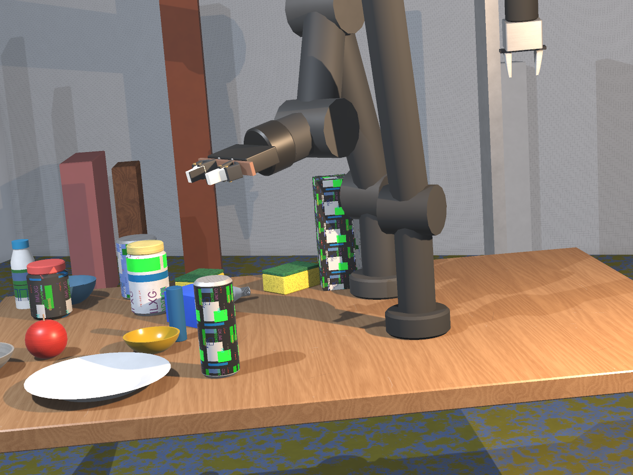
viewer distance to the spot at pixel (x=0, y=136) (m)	5.68
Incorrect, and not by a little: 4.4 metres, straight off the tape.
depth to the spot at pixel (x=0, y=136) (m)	4.4
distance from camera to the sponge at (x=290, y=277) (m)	1.43
